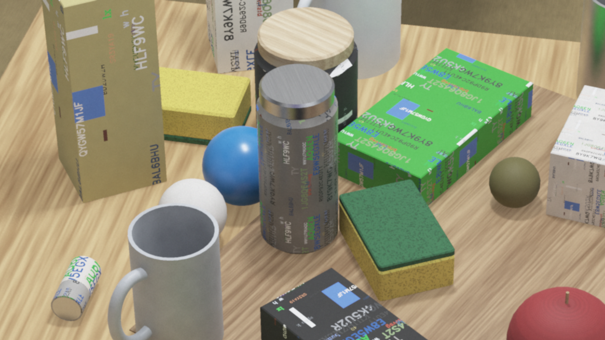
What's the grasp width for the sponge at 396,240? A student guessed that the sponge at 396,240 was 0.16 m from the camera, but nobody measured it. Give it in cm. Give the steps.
Depth ≈ 163.1 cm
Edges: (357, 261), (435, 218)
Span in the image = √((435 − 357)² + (261 − 218)²) = 89 px
Focal length ≈ 2030 px
Physical span = depth × span in the image / focal length = 163.1 × 89 / 2030 = 7.2 cm
